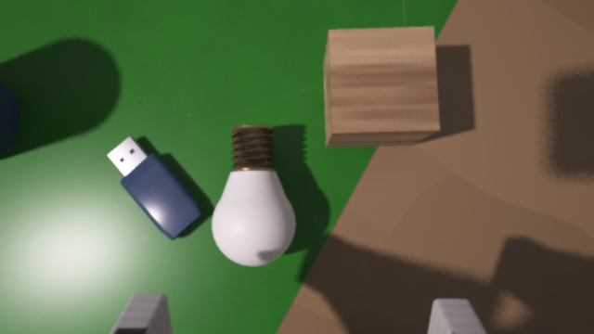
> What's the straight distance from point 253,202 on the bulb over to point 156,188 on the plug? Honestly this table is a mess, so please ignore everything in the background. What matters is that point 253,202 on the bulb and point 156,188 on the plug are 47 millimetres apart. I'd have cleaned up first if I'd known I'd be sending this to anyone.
47 millimetres
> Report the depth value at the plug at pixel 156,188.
About 156 millimetres
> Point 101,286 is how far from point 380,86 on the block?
About 136 millimetres
